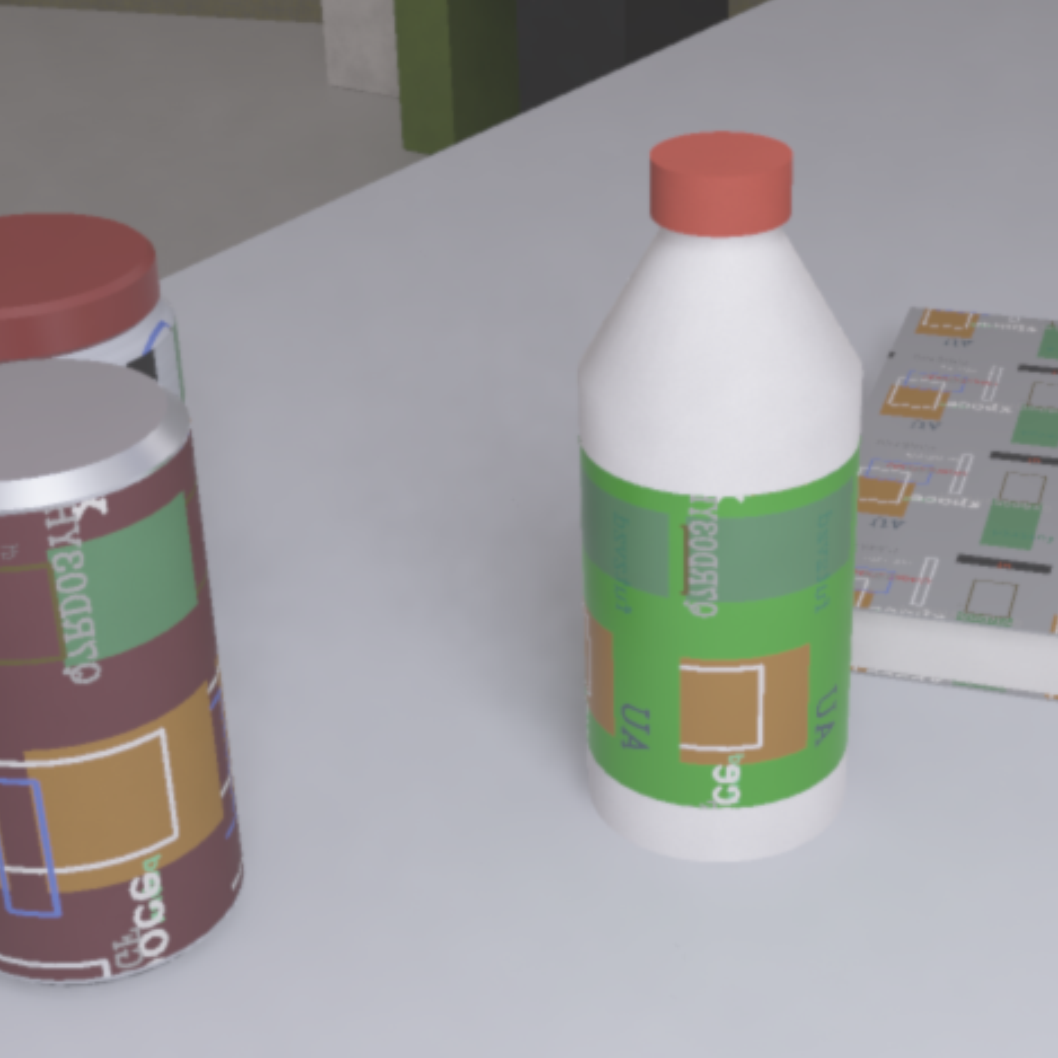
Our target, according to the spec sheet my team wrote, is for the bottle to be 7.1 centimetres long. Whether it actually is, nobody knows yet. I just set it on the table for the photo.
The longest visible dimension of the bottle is 16.6 centimetres.
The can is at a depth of 42.3 centimetres.
